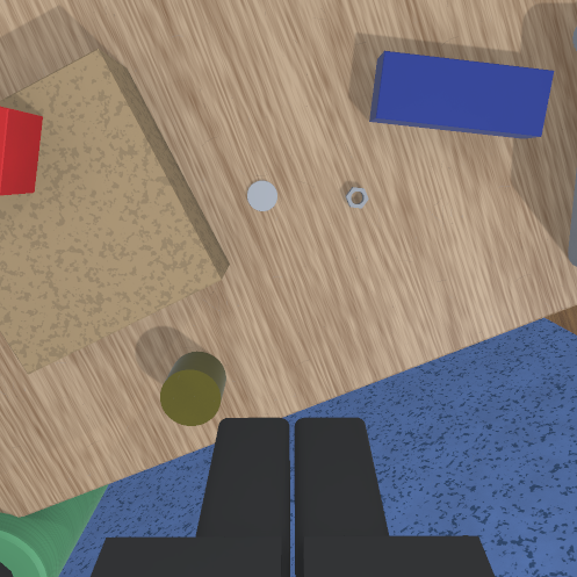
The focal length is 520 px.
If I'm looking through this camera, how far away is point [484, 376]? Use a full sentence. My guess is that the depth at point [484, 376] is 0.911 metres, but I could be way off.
In camera coordinates, point [484, 376] has a depth of 1.013 metres.
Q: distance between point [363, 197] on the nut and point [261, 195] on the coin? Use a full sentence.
The segment joining point [363, 197] on the nut and point [261, 195] on the coin has a length of 0.067 metres.
